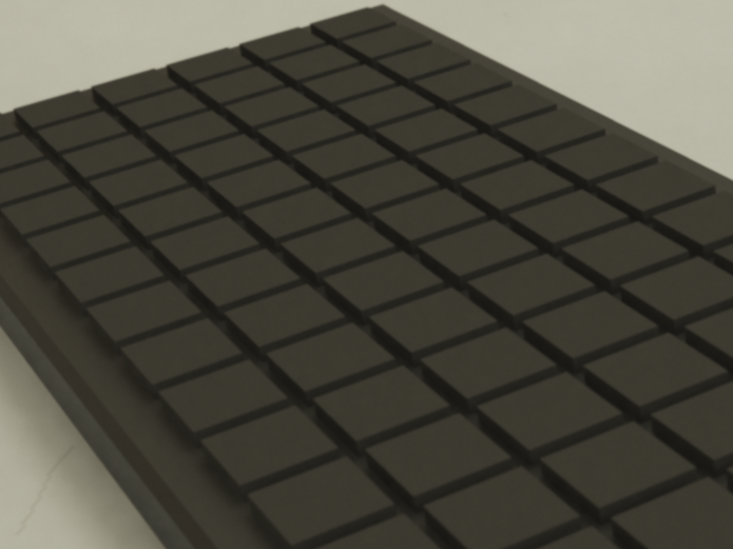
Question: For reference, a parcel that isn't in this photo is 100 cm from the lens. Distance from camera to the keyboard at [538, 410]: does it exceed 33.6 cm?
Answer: Nope

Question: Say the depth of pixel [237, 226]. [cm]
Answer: 35.5 cm

